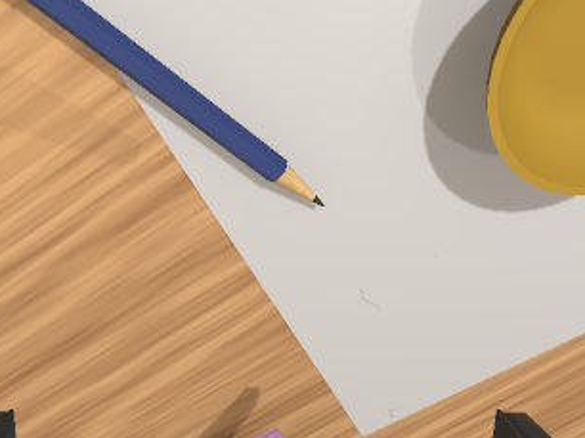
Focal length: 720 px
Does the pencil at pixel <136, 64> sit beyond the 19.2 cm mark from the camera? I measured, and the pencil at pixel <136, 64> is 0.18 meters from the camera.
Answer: no
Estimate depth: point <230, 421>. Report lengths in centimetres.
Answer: 26.8 cm
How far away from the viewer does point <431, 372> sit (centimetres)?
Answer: 27.7 cm
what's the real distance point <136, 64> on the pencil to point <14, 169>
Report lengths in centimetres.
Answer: 4.8 cm
